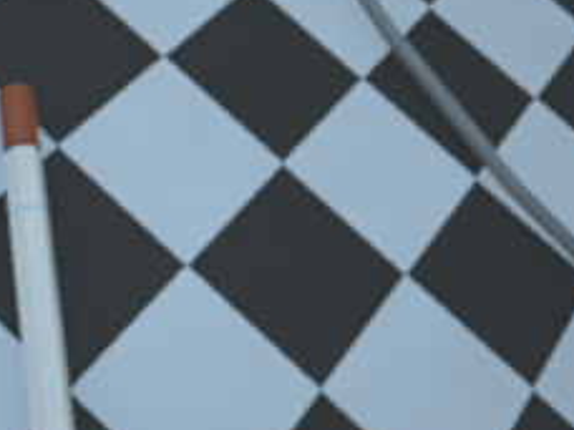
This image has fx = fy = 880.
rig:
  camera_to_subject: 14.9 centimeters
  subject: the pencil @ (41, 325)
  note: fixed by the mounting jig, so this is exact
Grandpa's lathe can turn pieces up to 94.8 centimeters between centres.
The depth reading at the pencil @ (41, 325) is 14.9 centimeters.
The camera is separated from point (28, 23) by 18.3 centimeters.
